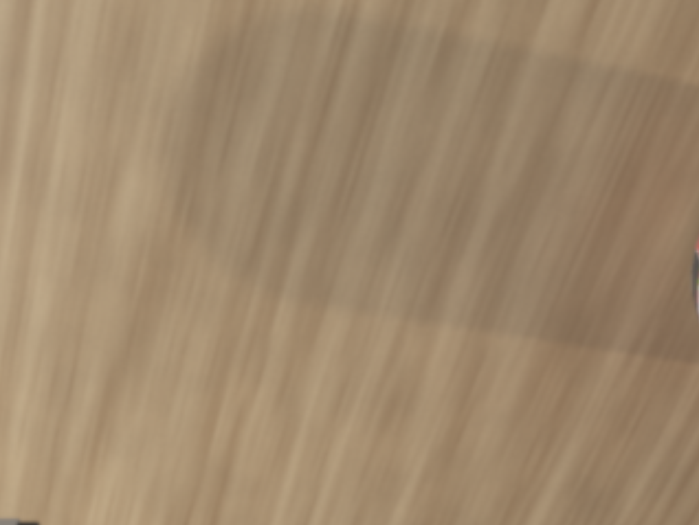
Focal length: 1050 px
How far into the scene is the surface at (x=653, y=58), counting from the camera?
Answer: 10 inches.
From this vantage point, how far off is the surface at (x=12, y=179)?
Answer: 11 inches.
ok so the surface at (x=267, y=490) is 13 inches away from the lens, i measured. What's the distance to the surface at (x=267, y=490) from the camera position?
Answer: 13 inches.
